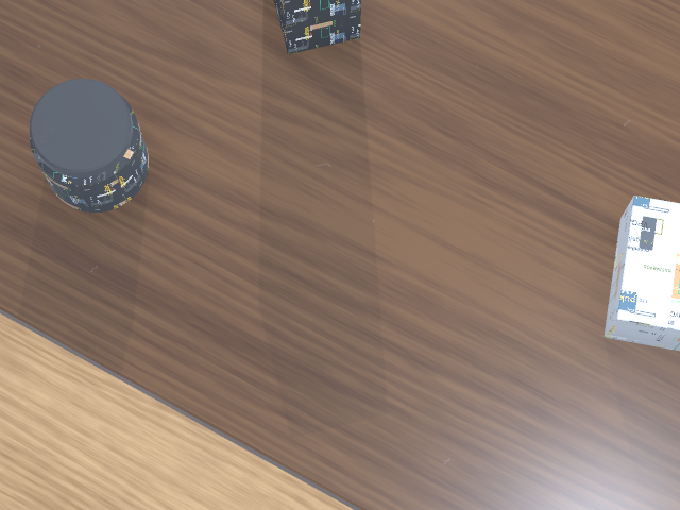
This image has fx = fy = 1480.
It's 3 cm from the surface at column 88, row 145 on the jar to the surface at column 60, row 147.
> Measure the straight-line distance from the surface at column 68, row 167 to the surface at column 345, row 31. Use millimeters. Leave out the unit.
367
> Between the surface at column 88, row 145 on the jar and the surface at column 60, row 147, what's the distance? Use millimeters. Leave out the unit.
30
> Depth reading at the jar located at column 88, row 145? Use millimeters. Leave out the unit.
1552
